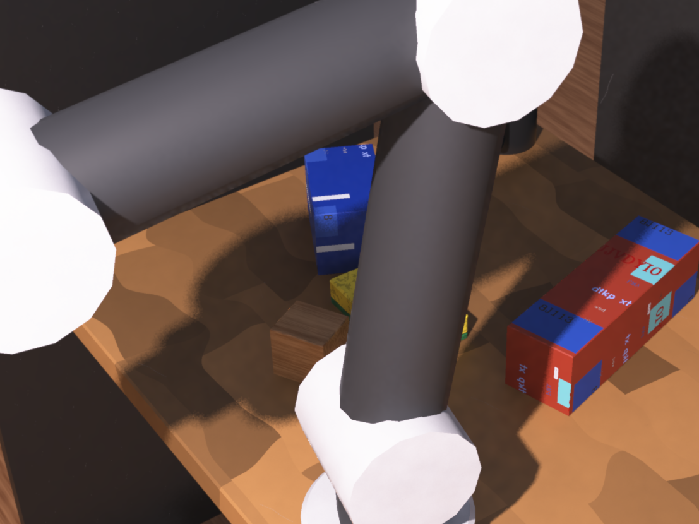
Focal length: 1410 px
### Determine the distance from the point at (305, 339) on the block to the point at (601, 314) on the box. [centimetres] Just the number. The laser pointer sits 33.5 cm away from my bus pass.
24.4

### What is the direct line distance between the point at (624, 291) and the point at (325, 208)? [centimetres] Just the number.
28.4

